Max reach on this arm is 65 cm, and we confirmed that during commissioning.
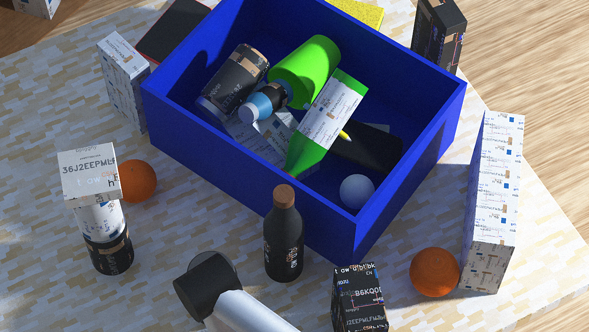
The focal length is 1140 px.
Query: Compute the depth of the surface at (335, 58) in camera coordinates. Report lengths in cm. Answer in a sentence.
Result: It's about 184 cm away.
